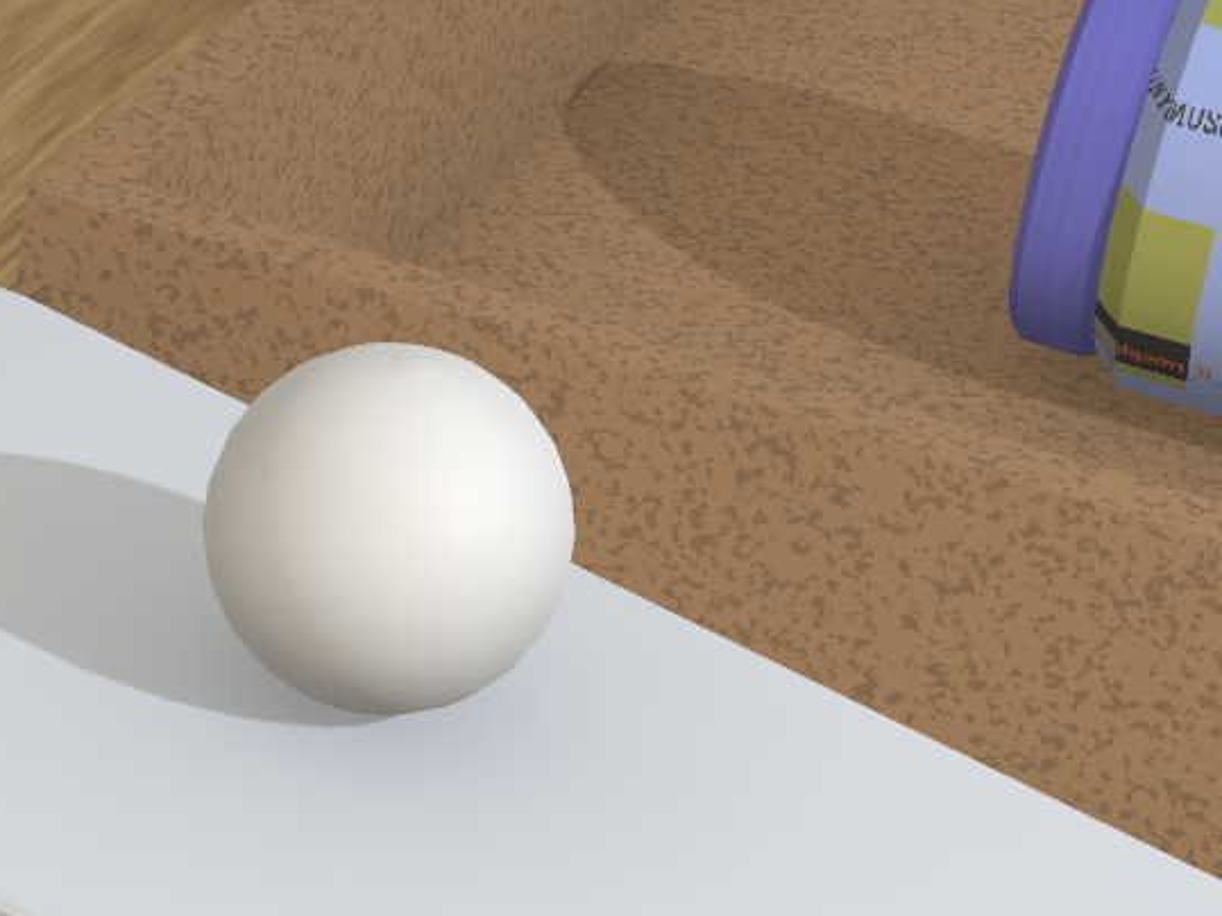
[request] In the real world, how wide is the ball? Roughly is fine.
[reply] Around 4 cm across.
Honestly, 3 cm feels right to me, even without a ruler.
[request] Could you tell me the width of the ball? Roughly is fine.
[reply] 4 cm, roughly.
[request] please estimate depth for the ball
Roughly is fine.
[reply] About 52 cm from the camera.
